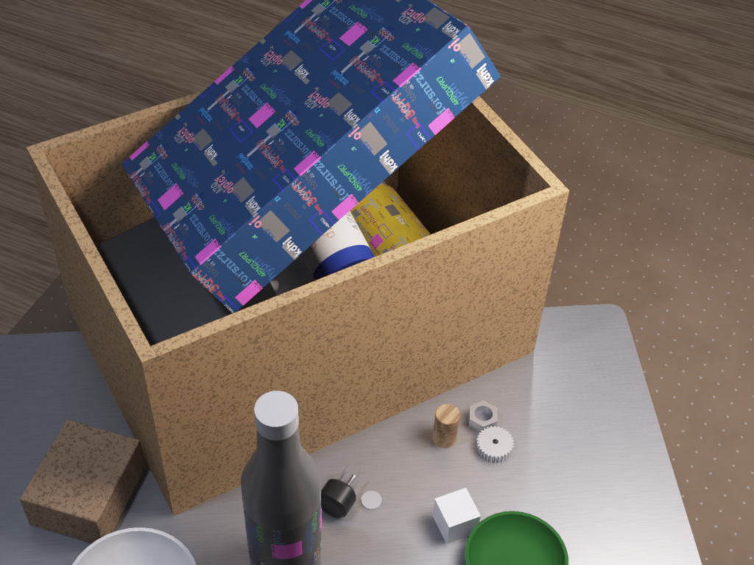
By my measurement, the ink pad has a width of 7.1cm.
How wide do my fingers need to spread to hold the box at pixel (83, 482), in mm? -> Roughly 80 millimetres
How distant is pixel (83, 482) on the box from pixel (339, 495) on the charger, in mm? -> Roughly 215 millimetres
